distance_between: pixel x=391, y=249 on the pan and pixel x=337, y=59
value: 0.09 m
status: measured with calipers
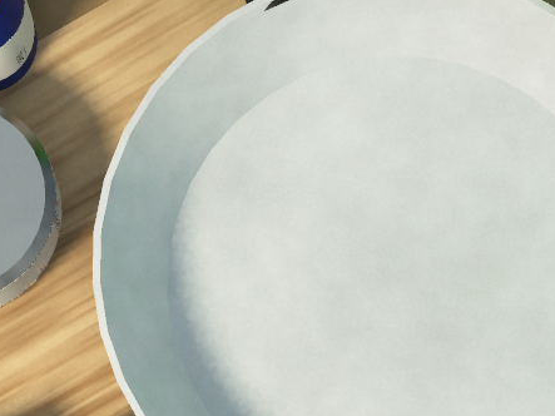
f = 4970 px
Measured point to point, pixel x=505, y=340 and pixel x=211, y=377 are 0.13 m apart.
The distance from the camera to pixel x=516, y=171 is 2.21 m.
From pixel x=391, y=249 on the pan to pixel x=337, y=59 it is 0.09 m.
